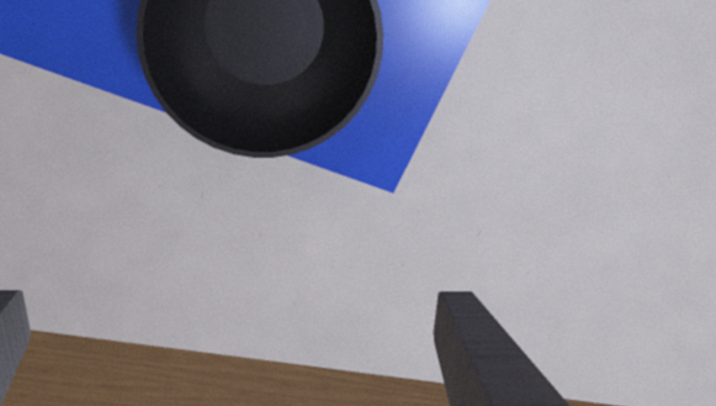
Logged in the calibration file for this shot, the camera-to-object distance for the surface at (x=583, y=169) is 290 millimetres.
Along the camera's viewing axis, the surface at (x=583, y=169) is 290 millimetres out.
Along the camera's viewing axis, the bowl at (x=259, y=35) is 250 millimetres out.
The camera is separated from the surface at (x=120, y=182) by 278 millimetres.
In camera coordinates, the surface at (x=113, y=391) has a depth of 960 millimetres.
